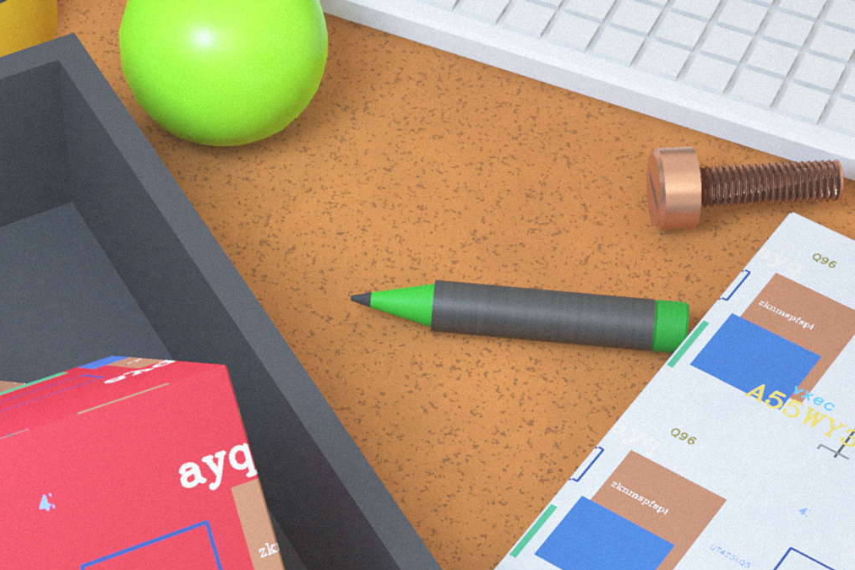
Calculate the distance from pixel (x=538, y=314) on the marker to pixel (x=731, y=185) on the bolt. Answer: 0.098 m
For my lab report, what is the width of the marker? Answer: 0.018 m
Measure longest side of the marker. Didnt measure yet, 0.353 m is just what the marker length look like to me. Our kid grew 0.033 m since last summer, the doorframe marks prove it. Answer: 0.121 m
